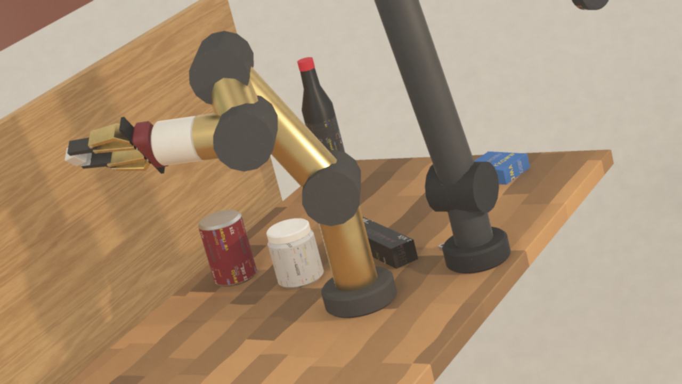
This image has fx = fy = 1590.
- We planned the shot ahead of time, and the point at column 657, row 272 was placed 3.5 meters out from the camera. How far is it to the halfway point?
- 1.75 meters.
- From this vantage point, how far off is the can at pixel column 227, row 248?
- 2.28 meters.
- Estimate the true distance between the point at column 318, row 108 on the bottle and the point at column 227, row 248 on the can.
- 0.39 meters.
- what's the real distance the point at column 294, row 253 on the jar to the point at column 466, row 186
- 0.27 meters.
